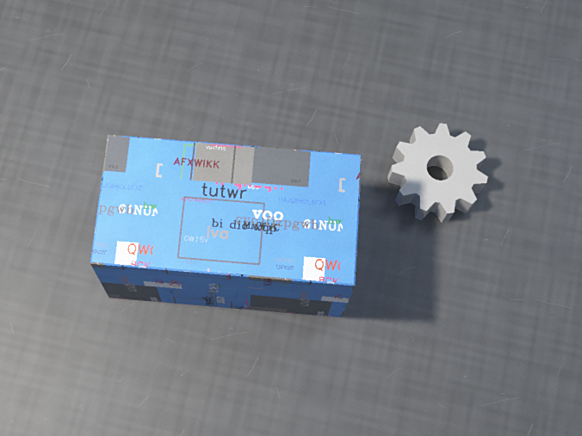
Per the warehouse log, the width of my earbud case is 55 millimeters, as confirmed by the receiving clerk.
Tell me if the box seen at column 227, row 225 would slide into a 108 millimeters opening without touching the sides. no
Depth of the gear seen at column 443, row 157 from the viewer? I'd say 605 millimeters.
